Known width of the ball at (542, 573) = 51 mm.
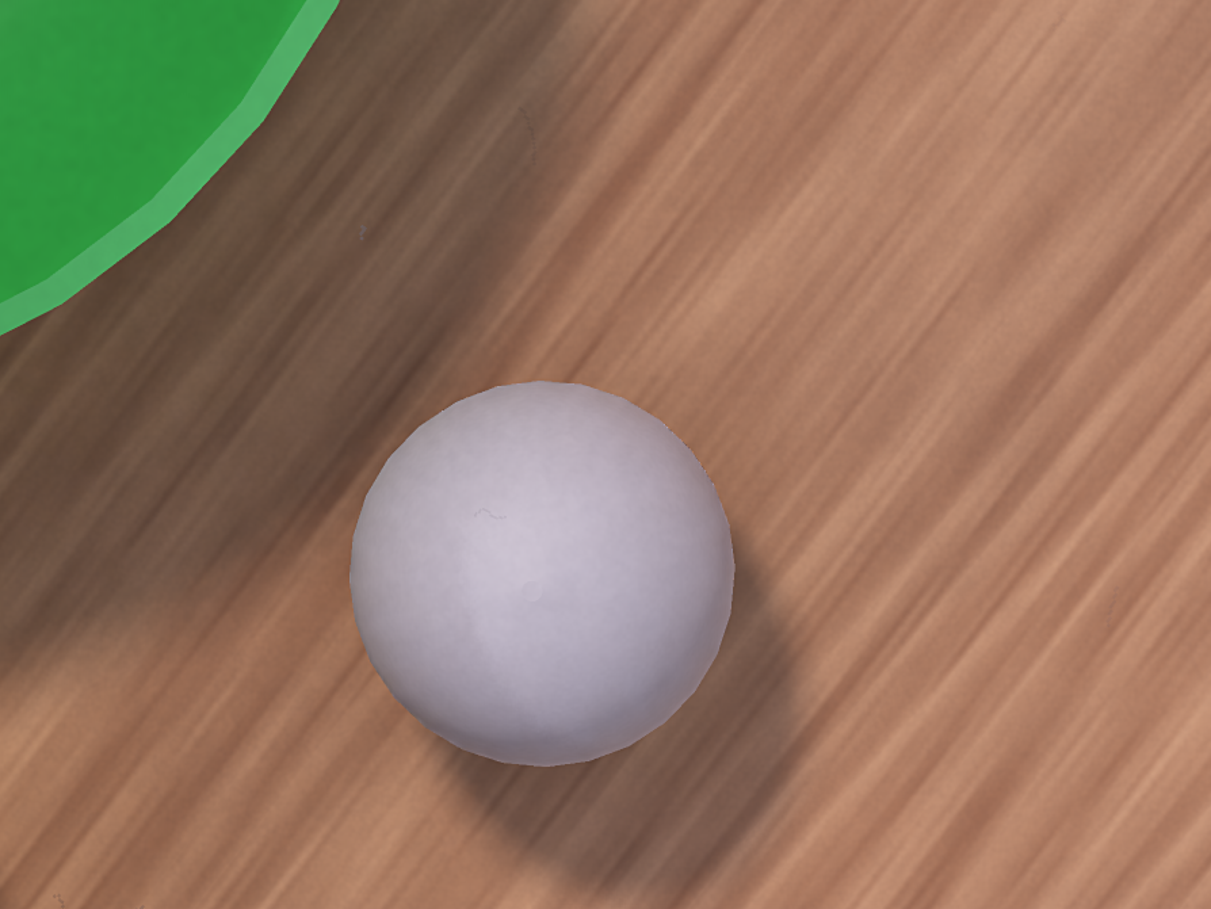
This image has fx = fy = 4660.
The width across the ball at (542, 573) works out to 51 mm.
